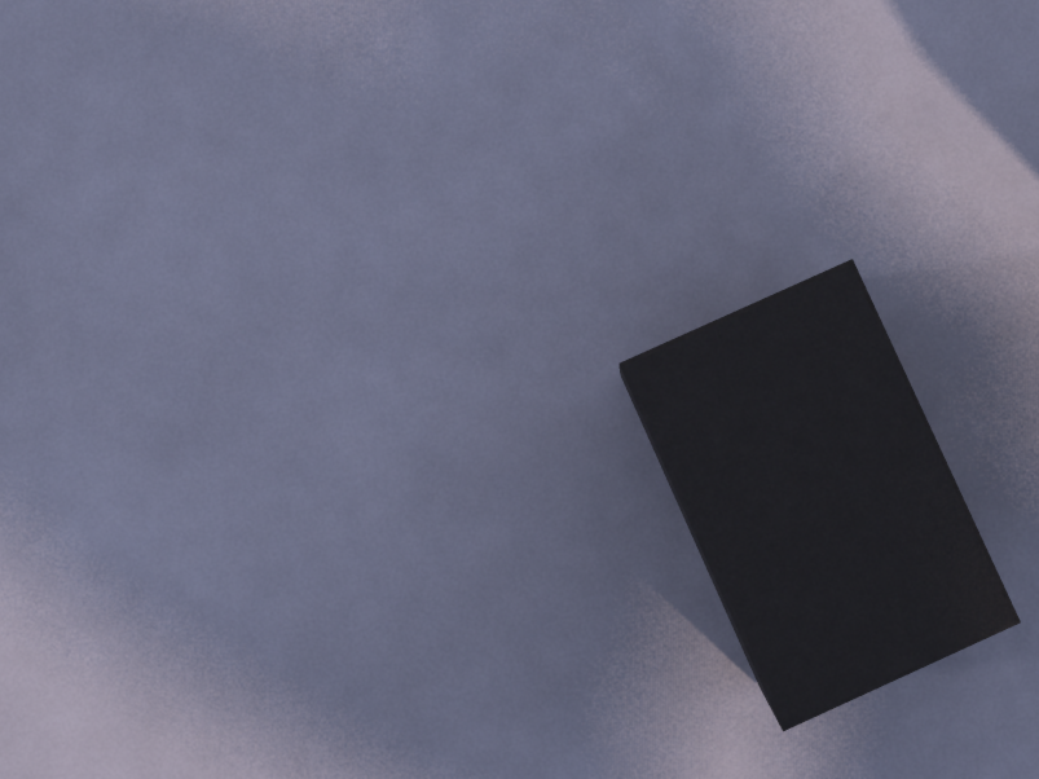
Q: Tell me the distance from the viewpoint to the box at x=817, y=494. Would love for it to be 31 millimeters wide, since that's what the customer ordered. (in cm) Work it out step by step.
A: Real span ≈ 4.1 cm
Edges: (697, 549), (936, 439)
Span in the image = √((936 − 697)² + (549 − 439)²) = 263 px
Focal length ≈ 1760 px
Distance from the camera = focal length × real span / span in the image = 1760 × 4.1 / 263 = 27.4 cm
